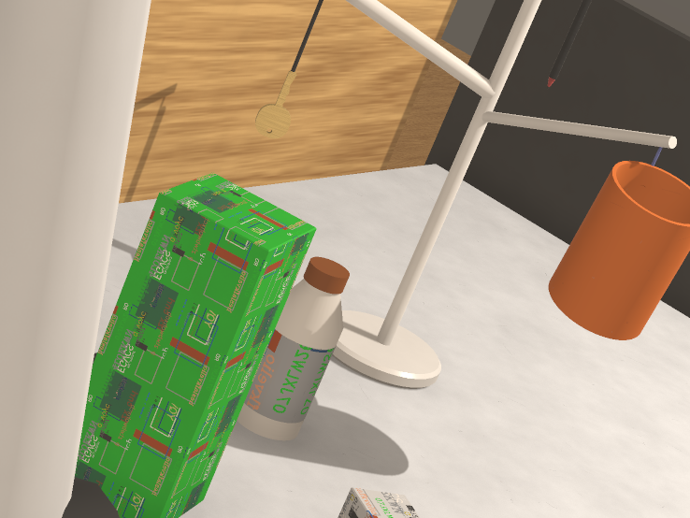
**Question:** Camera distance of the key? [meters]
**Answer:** about 1.62 m

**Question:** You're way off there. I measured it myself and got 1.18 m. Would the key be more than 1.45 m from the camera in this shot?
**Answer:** no

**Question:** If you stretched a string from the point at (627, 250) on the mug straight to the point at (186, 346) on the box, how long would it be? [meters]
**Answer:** about 0.25 m

